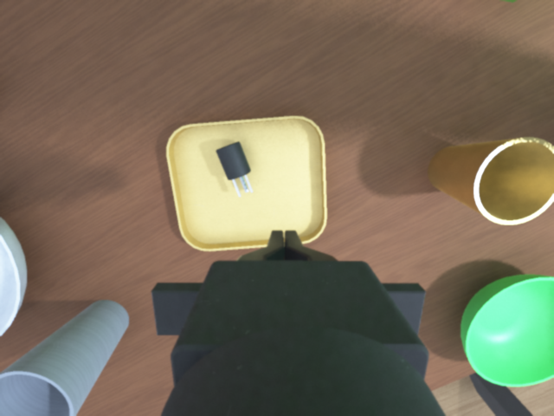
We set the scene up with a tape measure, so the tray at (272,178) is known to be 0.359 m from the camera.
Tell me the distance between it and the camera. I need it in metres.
0.359 m, going by the figure you gave.
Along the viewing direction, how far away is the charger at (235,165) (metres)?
The camera is 0.319 m from the charger at (235,165).
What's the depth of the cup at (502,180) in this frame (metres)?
Depth: 0.316 m.
